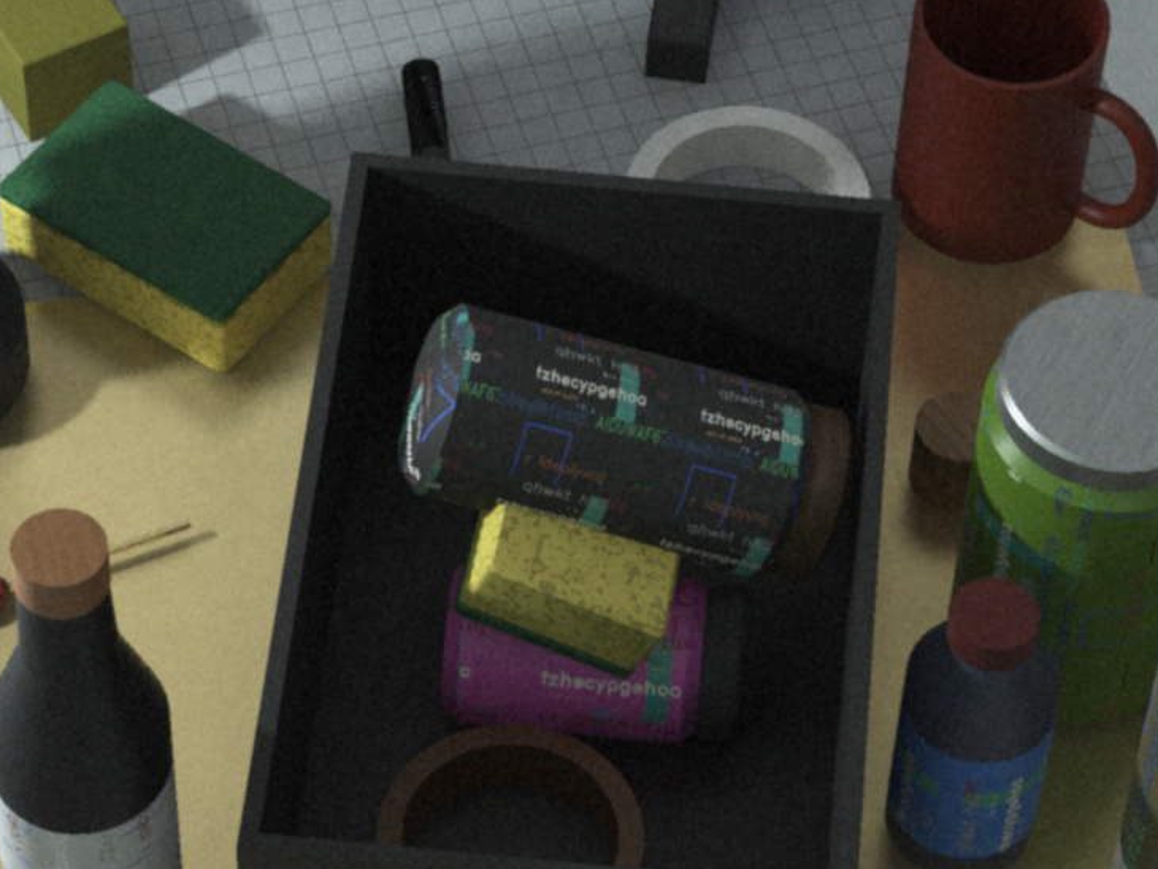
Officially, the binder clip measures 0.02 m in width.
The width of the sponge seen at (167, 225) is 0.08 m.
